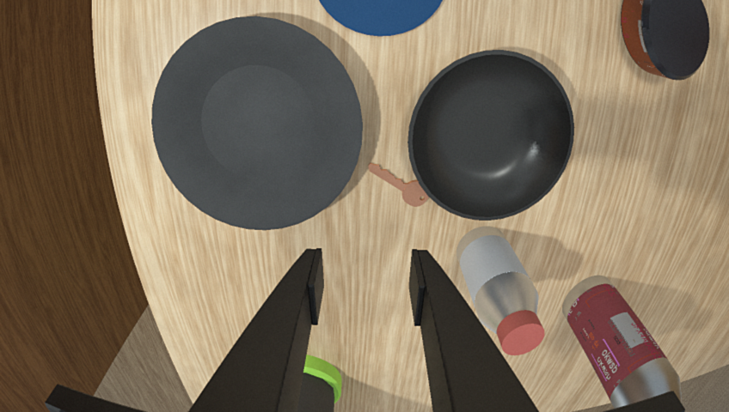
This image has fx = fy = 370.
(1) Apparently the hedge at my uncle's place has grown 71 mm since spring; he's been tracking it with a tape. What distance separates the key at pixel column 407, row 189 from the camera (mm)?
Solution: 279 mm
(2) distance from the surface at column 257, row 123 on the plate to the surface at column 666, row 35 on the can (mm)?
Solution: 316 mm
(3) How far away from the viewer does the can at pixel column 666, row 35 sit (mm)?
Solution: 187 mm
